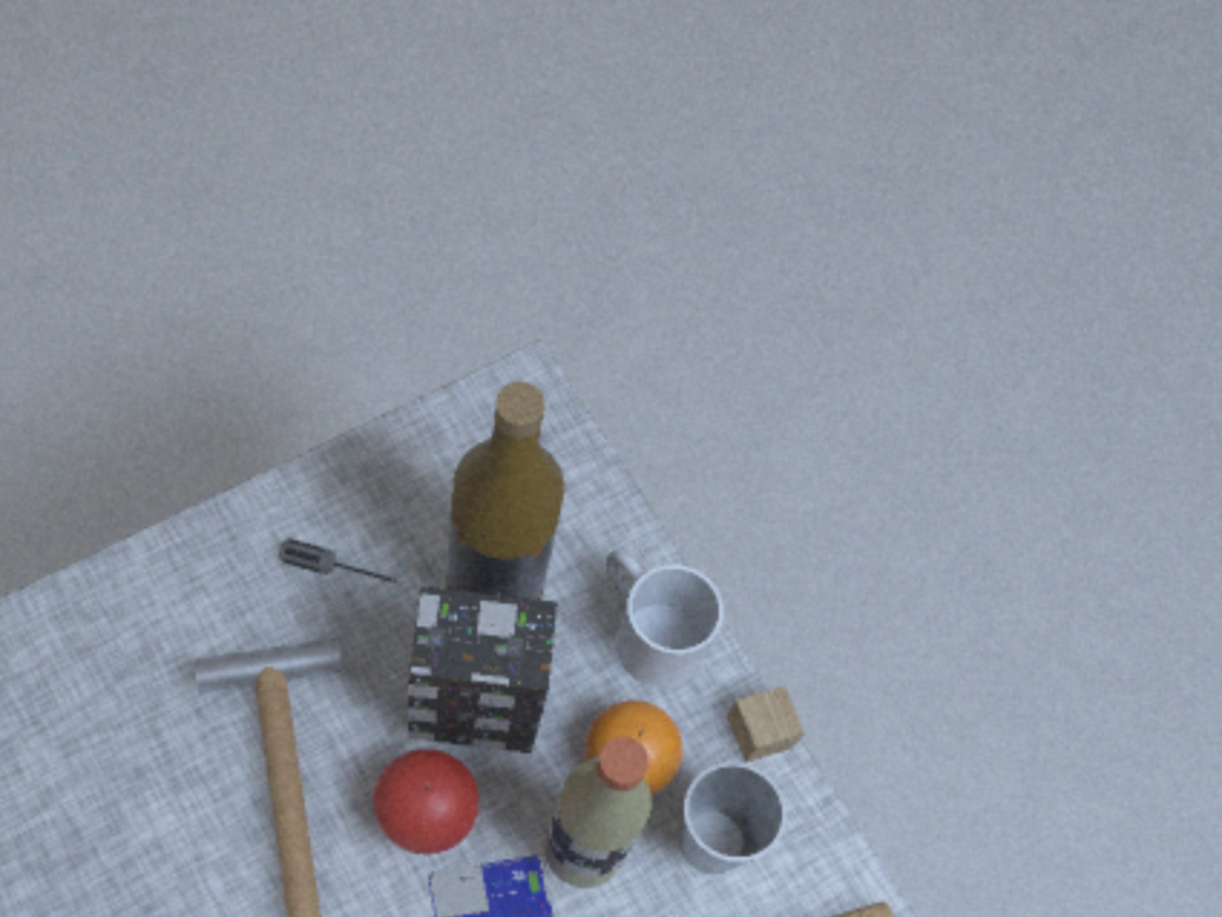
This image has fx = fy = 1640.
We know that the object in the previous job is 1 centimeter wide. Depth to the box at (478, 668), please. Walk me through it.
Physical size ≈ 9.1 cm
Endpoints: (413, 662), (547, 678)
Size in the image = √((547 - 413)² + (678 - 662)²) = 135 px
Distance = focal length · physical size / size in the image = 1640 · 9.1 / 135 = 110.5 cm
